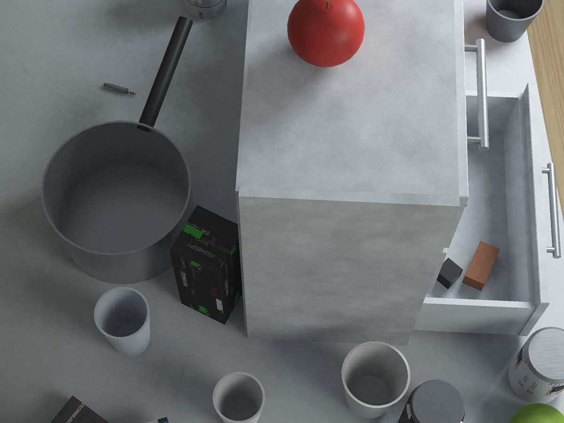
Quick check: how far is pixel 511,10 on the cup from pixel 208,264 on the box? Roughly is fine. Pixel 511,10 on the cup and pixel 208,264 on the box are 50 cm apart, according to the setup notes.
50 cm
